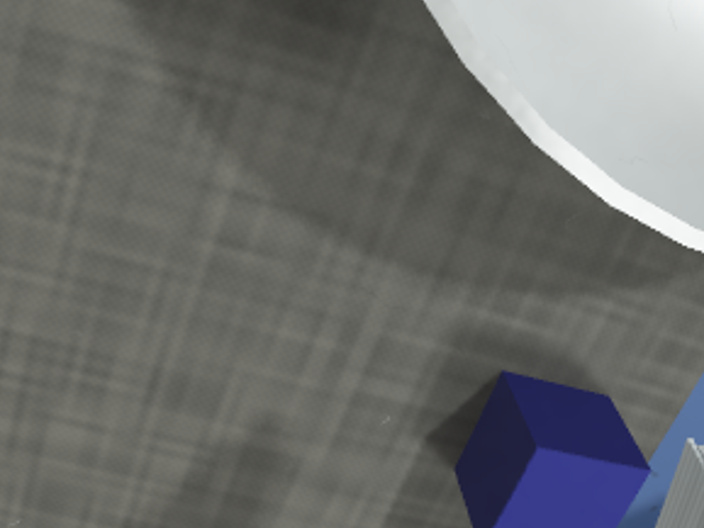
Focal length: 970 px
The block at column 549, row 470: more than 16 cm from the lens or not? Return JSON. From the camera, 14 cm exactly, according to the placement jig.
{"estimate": false}

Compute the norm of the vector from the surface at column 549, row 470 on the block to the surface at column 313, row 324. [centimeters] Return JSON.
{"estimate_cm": 4}

